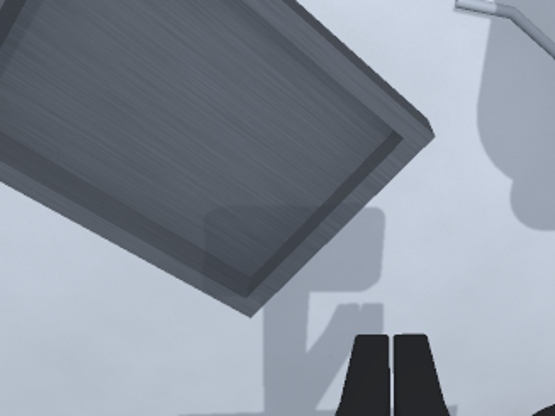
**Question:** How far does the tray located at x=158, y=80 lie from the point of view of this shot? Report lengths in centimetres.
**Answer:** Around 15.8 centimetres

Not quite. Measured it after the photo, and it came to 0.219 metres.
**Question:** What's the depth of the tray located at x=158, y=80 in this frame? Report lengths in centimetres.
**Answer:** 21.9 centimetres

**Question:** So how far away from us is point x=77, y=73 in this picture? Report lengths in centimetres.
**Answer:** Around 22.2 centimetres

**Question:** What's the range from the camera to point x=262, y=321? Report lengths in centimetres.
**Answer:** Around 29.2 centimetres

